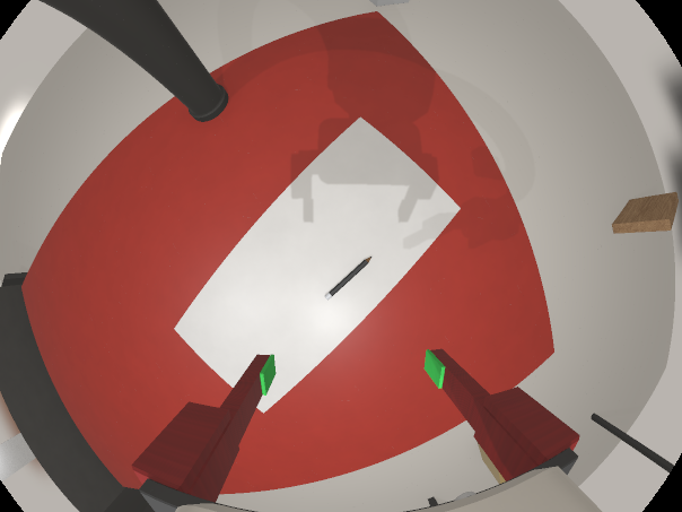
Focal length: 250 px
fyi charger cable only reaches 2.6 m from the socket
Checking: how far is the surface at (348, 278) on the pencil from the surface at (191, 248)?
Measured in 3D, the distance from the surface at (348, 278) on the pencil to the surface at (191, 248) is 0.303 m.
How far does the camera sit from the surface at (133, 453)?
The z-distance from the camera to the surface at (133, 453) is 0.415 m.
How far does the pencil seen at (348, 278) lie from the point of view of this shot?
The z-distance from the camera to the pencil seen at (348, 278) is 0.41 m.
